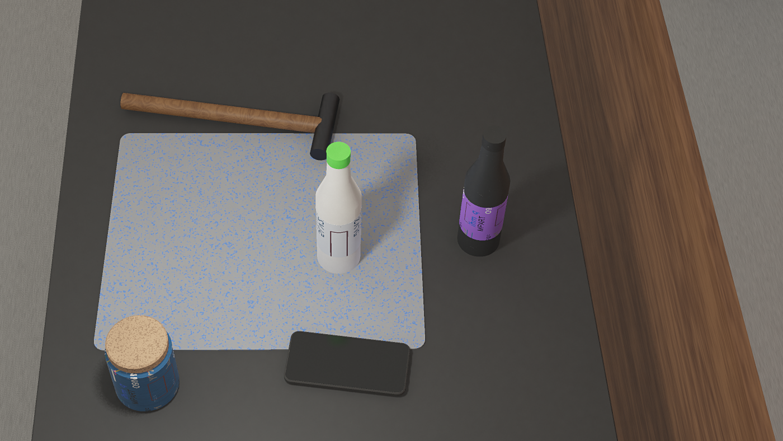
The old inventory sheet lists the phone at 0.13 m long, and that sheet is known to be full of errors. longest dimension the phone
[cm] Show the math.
Depth ≈ 163.1 cm
Endpoints: (287, 356), (407, 370)
Size in the image = √((407 - 287)² + (370 - 356)²) = 121 px
Focal length ≈ 1250 px
True size = depth × size in the image / focal length = 163.1 × 121 / 1250 = 15.8 cm
